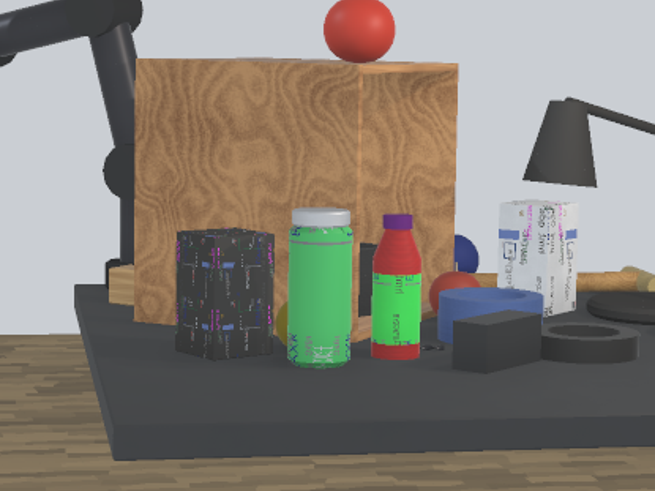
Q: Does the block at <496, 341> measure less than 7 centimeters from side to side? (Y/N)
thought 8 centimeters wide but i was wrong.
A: Y.
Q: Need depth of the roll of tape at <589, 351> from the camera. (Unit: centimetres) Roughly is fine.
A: 185 centimeters.
